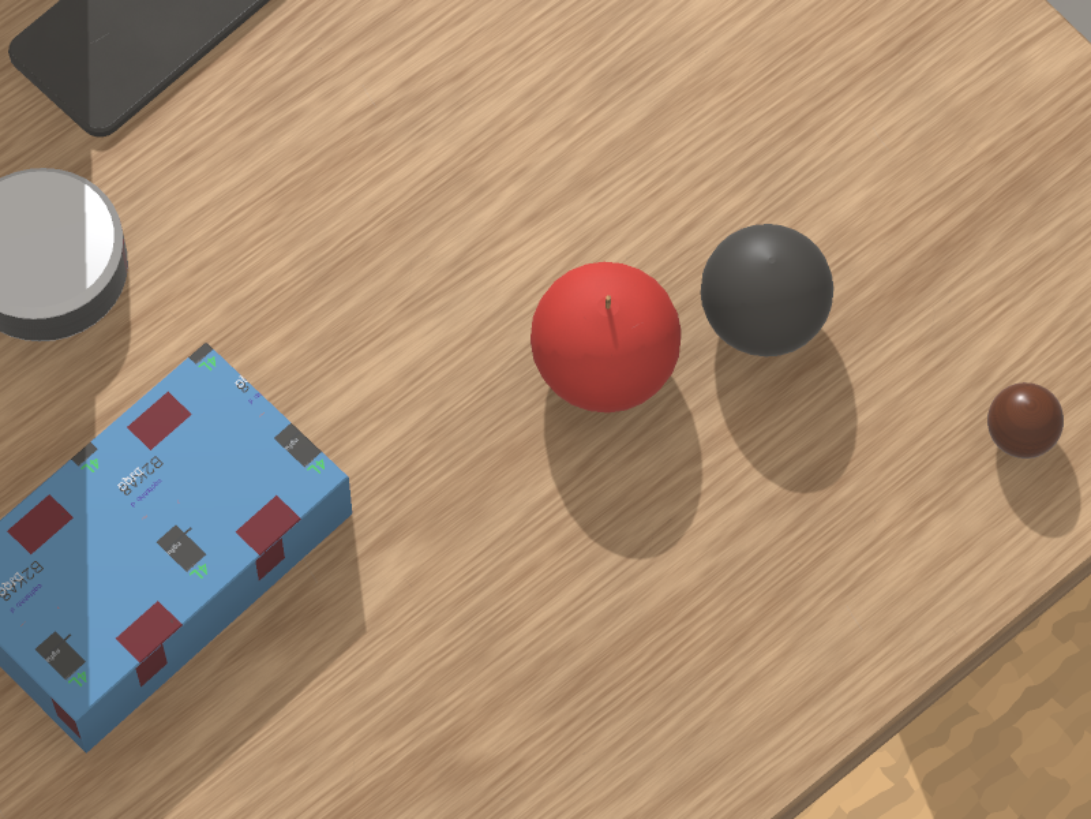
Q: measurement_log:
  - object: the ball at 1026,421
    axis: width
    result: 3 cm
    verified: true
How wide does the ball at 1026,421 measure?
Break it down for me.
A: Actual size = 3.0 cm, as given
Answer: 3.0 cm
